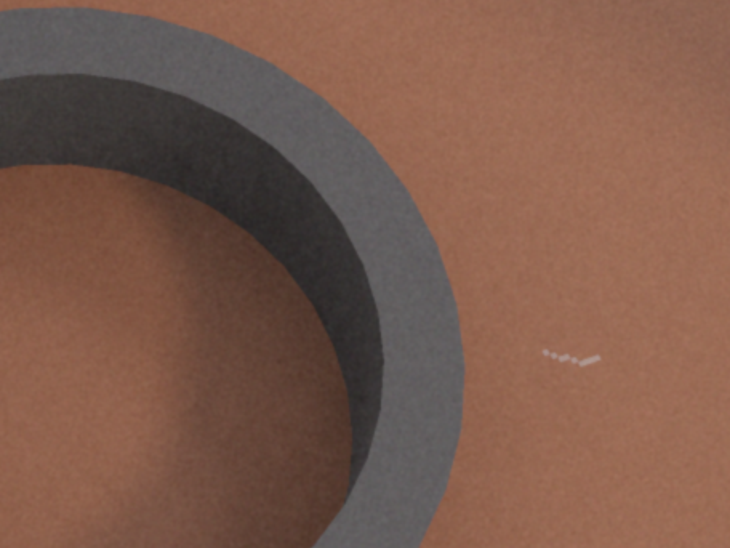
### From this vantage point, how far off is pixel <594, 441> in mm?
346

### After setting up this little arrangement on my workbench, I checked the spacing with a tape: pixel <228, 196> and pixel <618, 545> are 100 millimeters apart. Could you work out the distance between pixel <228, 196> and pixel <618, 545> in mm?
100

